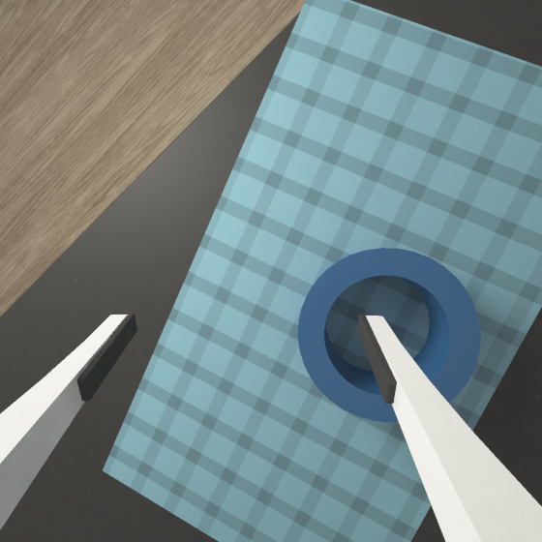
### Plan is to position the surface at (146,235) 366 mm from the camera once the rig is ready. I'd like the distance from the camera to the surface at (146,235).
around 299 mm

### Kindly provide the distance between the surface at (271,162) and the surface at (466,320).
around 176 mm

